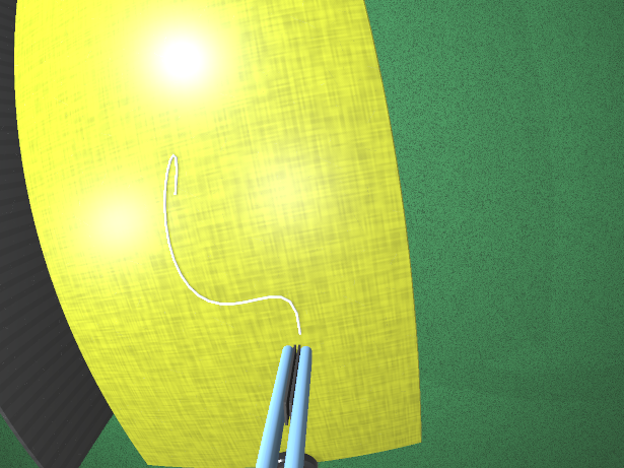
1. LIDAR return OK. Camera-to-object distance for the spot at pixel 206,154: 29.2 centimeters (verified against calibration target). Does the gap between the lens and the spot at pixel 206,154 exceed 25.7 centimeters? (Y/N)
Y
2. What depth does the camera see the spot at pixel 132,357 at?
Roughly 34.3 centimeters
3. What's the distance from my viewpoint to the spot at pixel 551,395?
Roughly 98.7 centimeters
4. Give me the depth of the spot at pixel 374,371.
Roughly 34.6 centimeters
